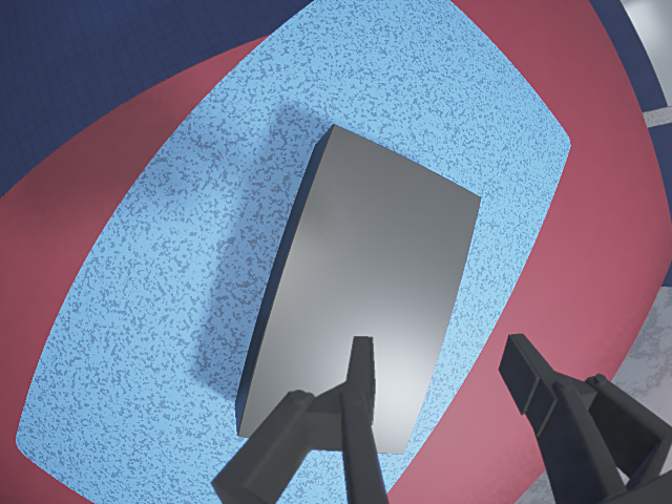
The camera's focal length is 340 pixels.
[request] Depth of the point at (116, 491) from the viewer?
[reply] 0.186 m
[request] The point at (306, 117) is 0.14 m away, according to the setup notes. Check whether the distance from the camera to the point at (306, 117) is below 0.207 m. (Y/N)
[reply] Y
